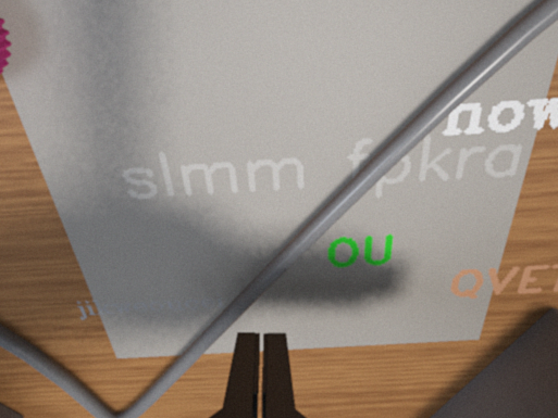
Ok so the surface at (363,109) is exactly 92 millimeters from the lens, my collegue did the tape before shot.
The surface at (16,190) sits 102 millimeters from the camera.
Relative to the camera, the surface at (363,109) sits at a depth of 92 millimeters.
